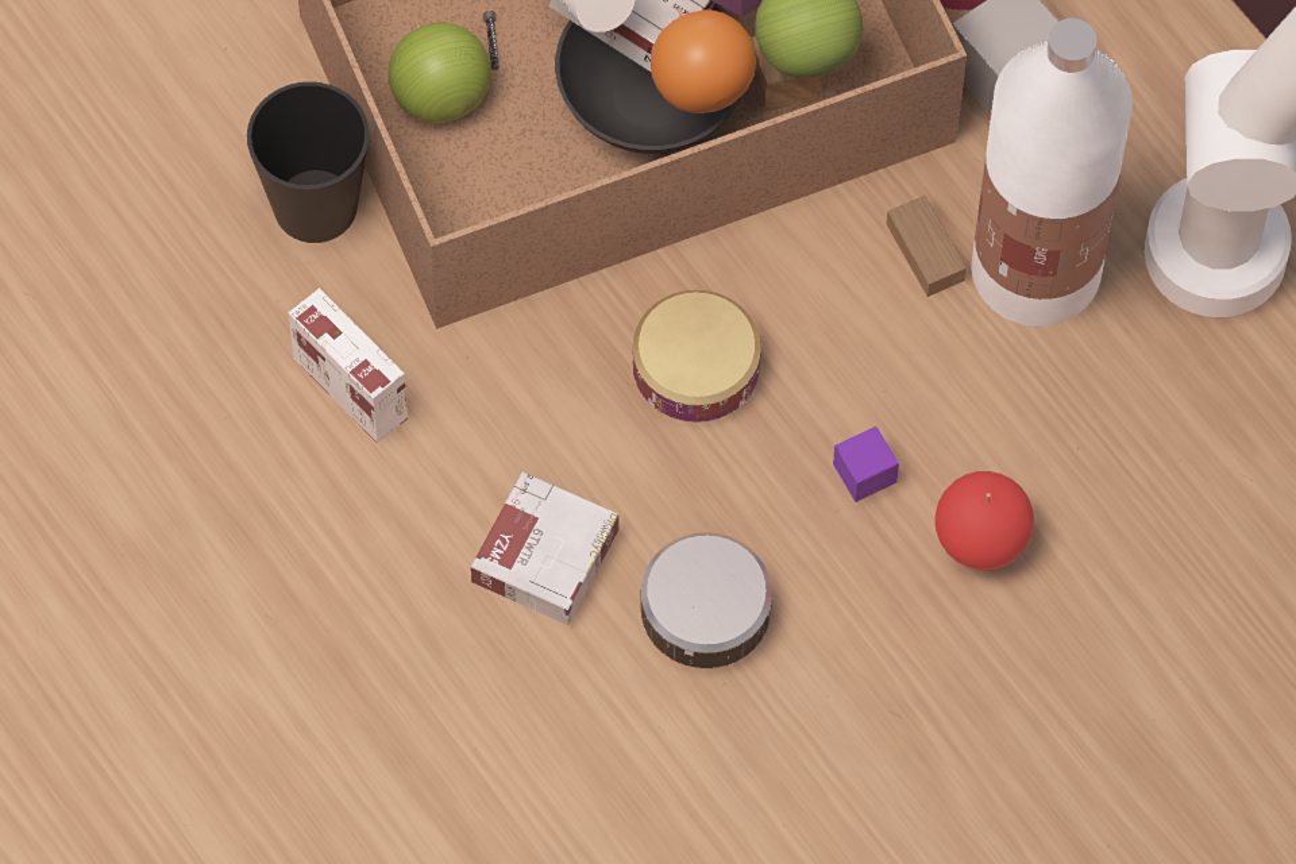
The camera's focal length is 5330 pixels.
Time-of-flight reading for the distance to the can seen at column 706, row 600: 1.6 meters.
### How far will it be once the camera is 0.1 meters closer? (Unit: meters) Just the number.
1.5

